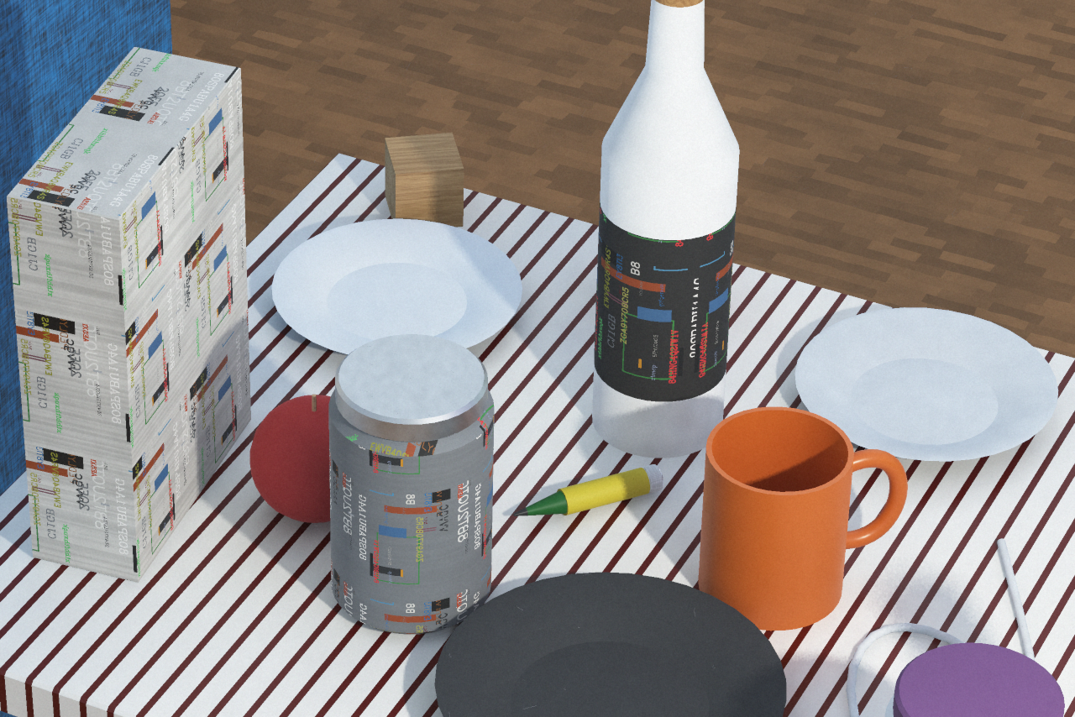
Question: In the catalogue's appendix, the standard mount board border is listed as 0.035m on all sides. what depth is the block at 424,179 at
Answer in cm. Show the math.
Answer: True size ≈ 4.9 cm
Edges: (385, 179), (463, 179)
Size in the image = 463 - 385 = 78 px
Focal length ≈ 3760 px
Distance = focal length · true size / size in the image = 3760 · 4.9 / 78 = 236.2 cm
